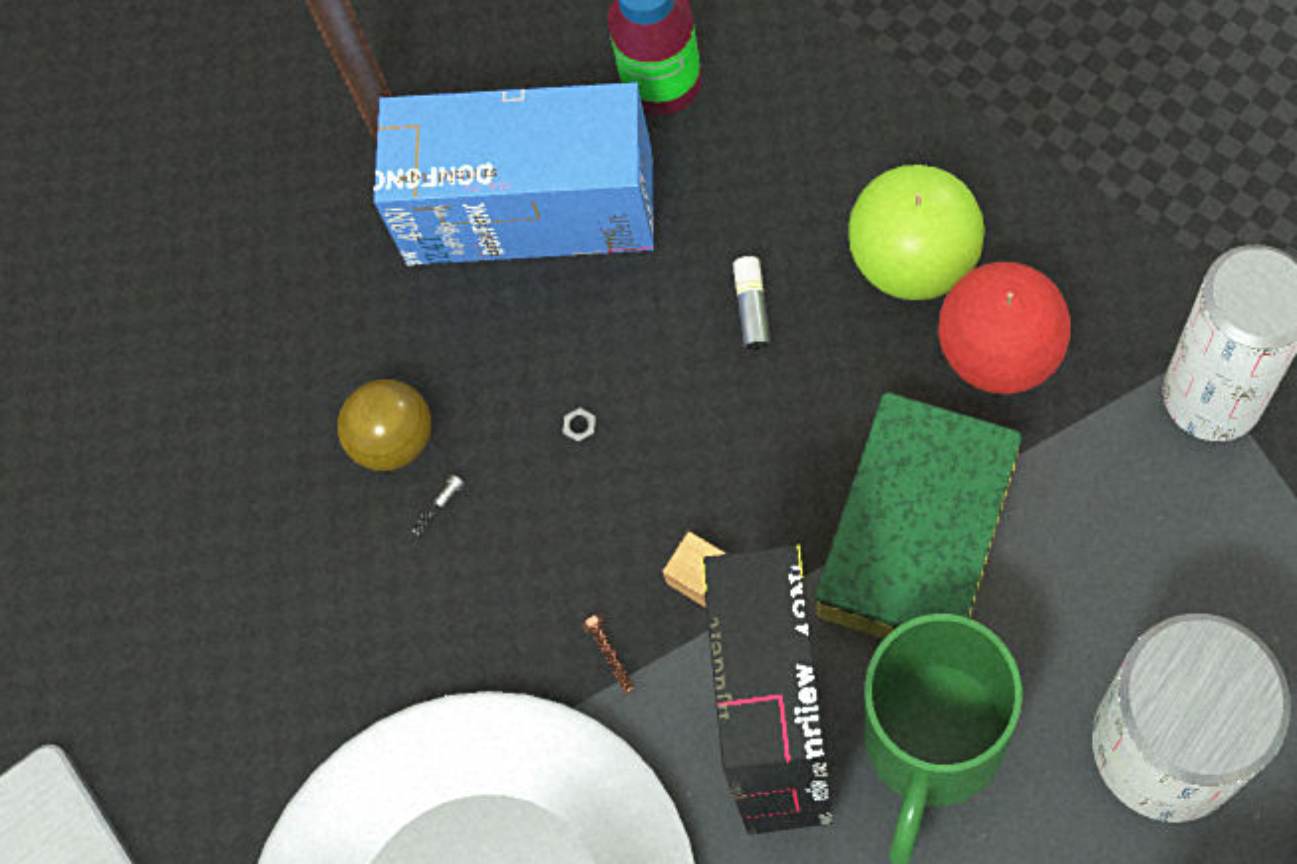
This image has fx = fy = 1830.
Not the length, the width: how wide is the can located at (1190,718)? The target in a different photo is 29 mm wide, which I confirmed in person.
about 70 mm

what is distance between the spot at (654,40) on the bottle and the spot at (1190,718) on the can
about 445 mm

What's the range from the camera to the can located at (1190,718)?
about 782 mm

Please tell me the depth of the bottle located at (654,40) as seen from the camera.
about 980 mm

